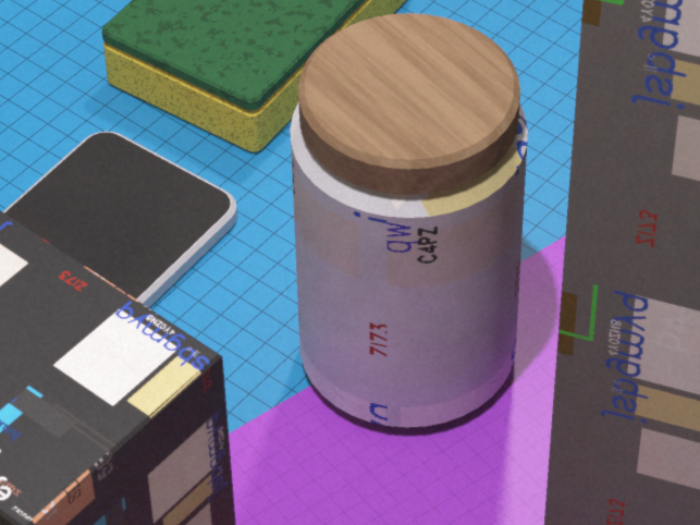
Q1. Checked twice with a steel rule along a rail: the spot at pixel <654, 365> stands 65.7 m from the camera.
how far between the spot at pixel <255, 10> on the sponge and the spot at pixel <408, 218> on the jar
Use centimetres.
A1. 20.6 centimeters

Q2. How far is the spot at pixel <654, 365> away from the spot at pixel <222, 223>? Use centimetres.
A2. 26.1 centimeters

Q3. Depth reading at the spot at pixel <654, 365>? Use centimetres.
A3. That 65.7 m doesn't fit this picture. I'd estimate 65.7 centimeters.

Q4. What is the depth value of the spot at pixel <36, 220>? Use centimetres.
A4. 88.3 centimeters

